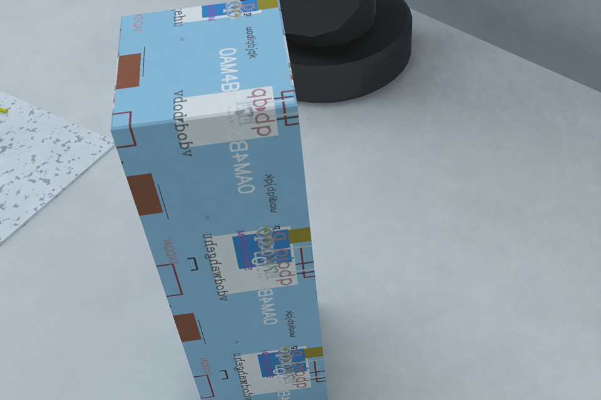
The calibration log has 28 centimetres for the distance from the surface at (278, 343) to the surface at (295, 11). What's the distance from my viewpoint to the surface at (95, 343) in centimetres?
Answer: about 46.5 centimetres
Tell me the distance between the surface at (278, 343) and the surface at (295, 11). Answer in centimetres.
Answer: 28 centimetres
